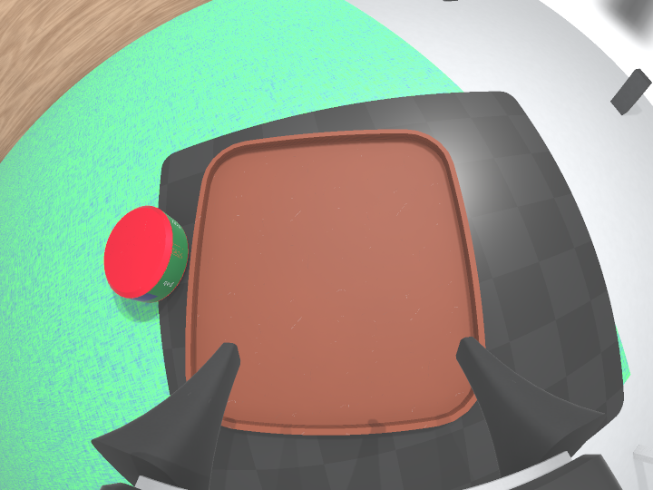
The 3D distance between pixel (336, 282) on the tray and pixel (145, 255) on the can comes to 15.8 cm.
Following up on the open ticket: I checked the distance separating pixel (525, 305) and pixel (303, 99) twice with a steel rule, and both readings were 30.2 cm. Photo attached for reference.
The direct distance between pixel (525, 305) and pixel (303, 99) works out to 30.2 cm.
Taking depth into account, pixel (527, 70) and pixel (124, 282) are 264.7 cm apart.
